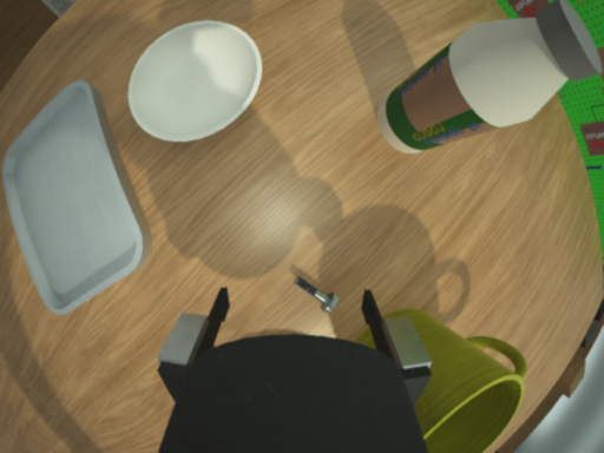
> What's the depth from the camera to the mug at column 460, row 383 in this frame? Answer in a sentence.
The mug at column 460, row 383 is at a depth of 92 mm.
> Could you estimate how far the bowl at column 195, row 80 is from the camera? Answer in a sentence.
The bowl at column 195, row 80 is at a depth of 148 mm.
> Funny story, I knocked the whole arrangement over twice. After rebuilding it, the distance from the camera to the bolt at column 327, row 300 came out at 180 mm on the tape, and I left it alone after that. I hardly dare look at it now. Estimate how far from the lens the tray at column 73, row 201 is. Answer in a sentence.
Relative to the camera, the tray at column 73, row 201 sits at a depth of 155 mm.
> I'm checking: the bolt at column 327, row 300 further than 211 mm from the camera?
Nope.
